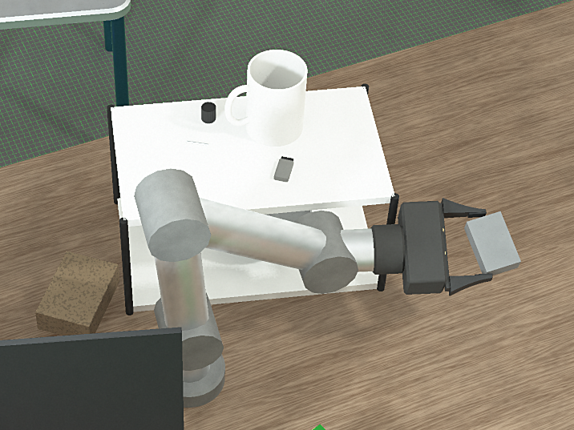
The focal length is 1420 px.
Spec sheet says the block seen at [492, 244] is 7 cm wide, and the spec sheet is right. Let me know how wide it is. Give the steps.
True size = 7.0 cm (given)
There's nothing to calculate: the width is 7.0 cm.
